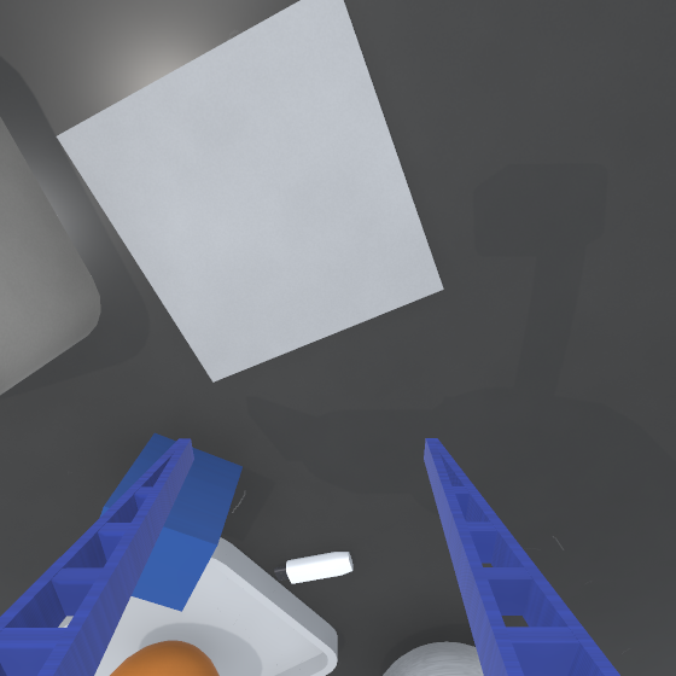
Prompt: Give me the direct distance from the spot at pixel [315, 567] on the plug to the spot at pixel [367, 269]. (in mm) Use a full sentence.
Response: The segment joining the spot at pixel [315, 567] on the plug and the spot at pixel [367, 269] has a length of 153 mm.

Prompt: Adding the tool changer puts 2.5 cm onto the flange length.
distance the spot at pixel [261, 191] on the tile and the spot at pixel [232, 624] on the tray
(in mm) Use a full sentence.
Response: The straight-line distance between the spot at pixel [261, 191] on the tile and the spot at pixel [232, 624] on the tray is 232 mm.

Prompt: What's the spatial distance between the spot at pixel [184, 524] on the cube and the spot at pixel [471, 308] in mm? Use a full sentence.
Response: The direct distance between the spot at pixel [184, 524] on the cube and the spot at pixel [471, 308] works out to 135 mm.

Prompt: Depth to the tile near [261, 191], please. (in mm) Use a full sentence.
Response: The range from the camera to the tile near [261, 191] is 137 mm.

